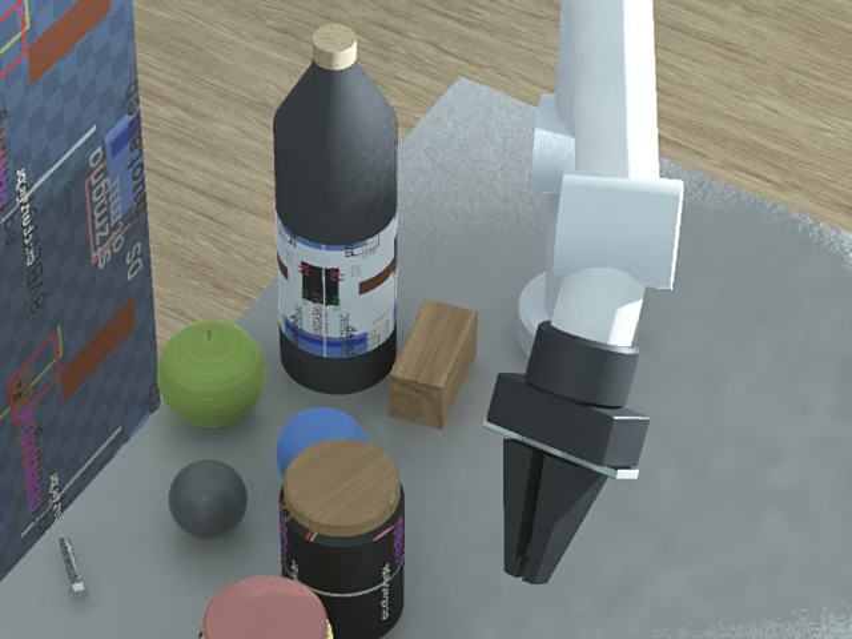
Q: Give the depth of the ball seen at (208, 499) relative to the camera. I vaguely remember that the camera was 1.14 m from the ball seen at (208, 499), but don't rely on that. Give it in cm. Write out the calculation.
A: Actual span ≈ 5.5 cm
Edge pixels: (168, 499), (246, 499)
Apparent span = 246 − 168 = 78 px
Focal length ≈ 3200 px
Distance from the camera = focal length × actual span / apparent span = 3200 × 5.5 / 78 = 225.6 cm
